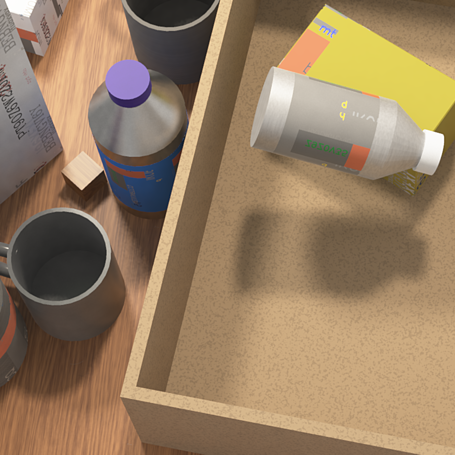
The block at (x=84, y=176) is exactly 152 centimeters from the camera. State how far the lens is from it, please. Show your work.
Distance from the camera ≈ 152.0 cm (from the question)
So the depth is 152.0 cm.
